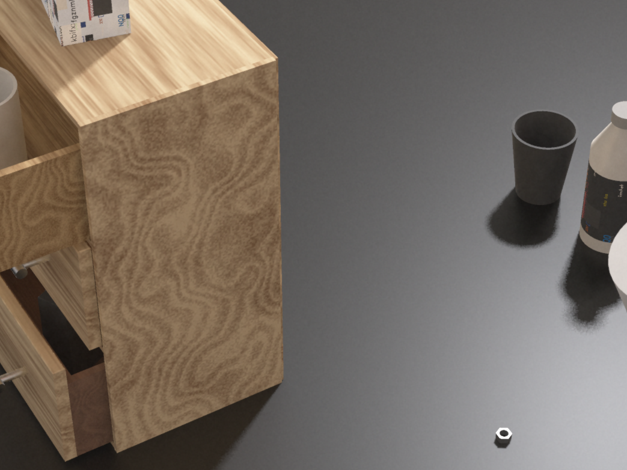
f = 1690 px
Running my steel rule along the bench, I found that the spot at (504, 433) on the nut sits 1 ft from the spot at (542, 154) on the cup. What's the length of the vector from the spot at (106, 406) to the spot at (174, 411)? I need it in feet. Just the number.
0.2
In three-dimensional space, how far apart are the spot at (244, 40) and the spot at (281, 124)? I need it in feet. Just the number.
1.6
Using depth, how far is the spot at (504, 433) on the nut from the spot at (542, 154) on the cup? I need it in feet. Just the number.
1
